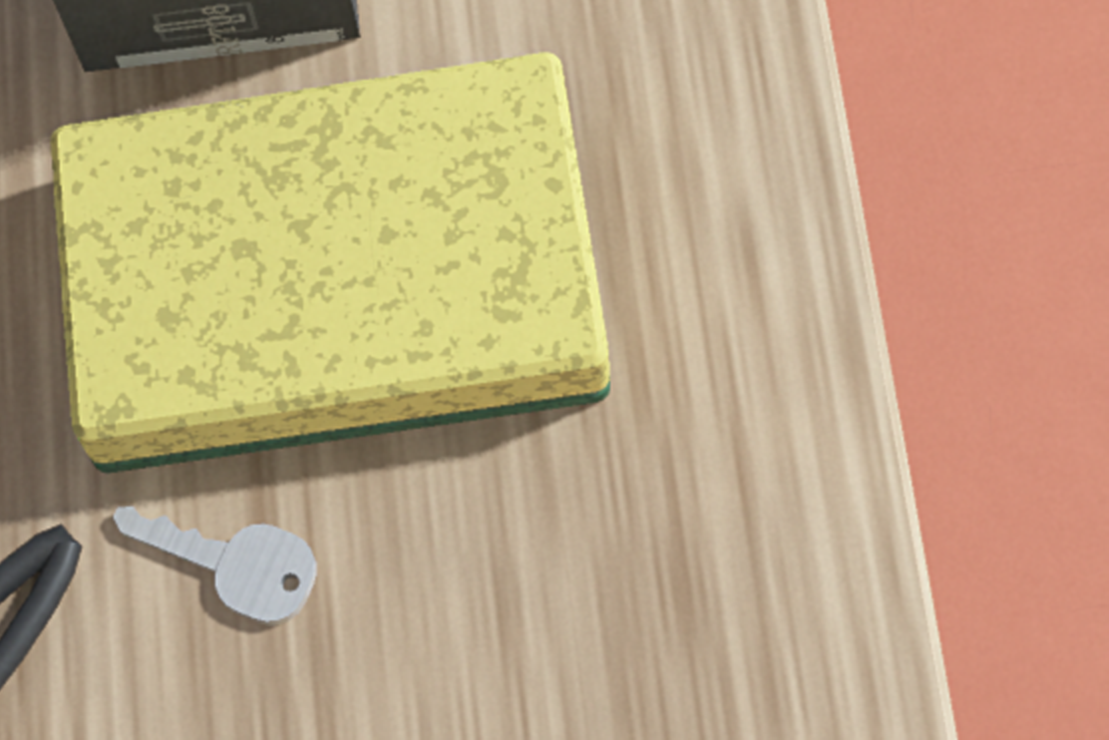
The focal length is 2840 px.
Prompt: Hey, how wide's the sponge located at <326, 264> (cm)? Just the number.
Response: 7.4

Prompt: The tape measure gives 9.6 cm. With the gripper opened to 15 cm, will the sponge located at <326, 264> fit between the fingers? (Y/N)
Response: Y.

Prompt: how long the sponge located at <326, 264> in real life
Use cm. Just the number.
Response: 14.1

